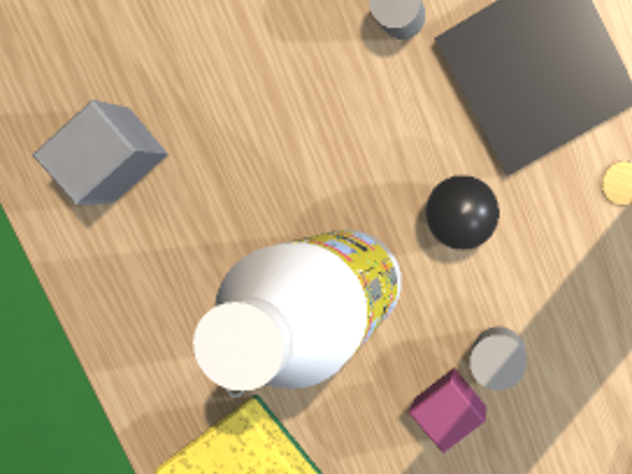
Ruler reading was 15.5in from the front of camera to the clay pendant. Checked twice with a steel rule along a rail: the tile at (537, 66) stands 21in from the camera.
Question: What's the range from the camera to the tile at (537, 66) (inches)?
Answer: 21in from the camera.

